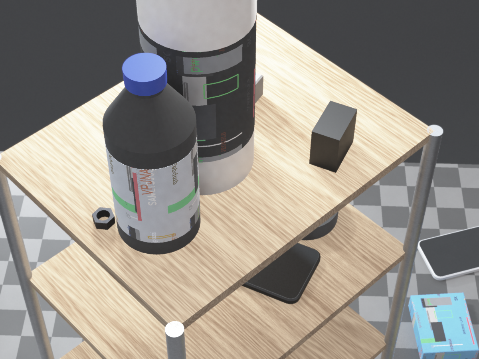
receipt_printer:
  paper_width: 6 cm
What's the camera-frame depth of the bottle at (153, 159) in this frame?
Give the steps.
Real size: about 6.5 cm
Opposite edges: (107, 156), (197, 151)
Size in the image = sqrt((197 - 107)^2 + (156 - 151)^2) = 90 px
Focal length: about 980 px
Distance = focal length * real size / size in the image = 980 * 6.5 / 90 = 70.8 cm
